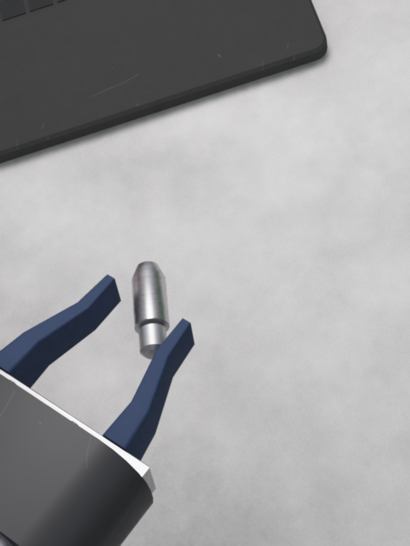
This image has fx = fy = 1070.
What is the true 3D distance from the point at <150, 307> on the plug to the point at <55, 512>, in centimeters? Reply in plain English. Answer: That's roughly 11 centimeters.
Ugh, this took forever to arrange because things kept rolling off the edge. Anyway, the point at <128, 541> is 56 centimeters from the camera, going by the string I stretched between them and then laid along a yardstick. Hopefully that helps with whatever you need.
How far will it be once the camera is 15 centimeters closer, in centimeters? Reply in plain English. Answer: It works out to 41 centimeters.
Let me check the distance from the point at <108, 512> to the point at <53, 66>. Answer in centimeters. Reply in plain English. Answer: I get 35 centimeters.
